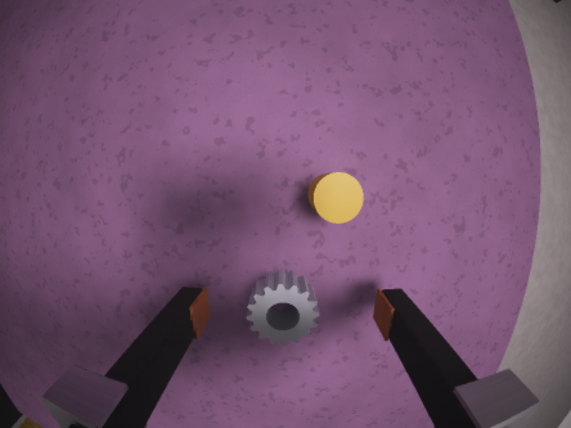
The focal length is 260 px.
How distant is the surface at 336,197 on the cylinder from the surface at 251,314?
0.066 m

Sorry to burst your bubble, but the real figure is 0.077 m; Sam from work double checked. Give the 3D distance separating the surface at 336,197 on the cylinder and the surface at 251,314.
0.077 m

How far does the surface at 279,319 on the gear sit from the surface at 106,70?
0.208 m

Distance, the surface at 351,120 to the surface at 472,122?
0.094 m

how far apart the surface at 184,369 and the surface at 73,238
0.133 m

